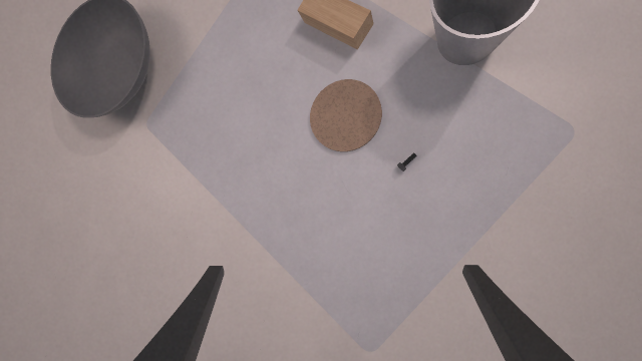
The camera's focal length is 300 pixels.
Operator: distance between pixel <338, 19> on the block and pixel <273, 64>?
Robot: 10.4 centimeters
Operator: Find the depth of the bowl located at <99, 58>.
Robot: 49.1 centimeters
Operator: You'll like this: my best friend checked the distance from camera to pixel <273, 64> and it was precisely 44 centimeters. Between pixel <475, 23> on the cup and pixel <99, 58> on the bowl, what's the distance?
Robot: 60.5 centimeters
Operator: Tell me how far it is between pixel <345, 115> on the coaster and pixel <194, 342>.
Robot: 33.1 centimeters
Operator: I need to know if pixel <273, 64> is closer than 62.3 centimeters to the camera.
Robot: yes
